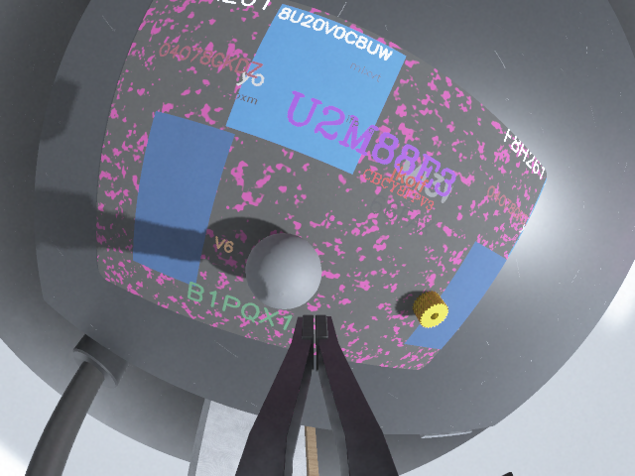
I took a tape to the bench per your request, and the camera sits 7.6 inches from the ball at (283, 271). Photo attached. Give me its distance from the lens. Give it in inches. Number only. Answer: 7.6
